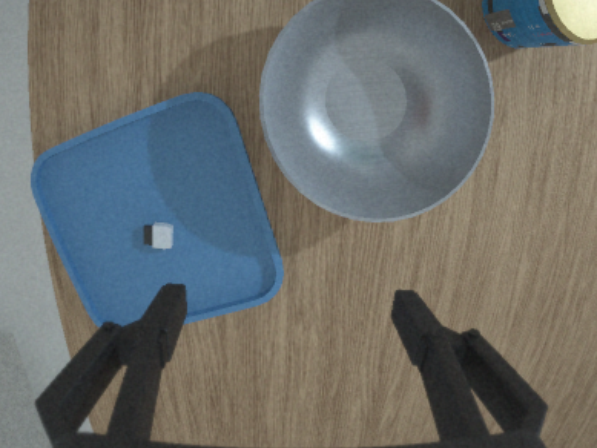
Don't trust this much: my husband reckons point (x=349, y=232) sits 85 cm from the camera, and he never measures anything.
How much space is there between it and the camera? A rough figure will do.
40 cm
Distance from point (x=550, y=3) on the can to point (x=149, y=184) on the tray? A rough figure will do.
37 cm
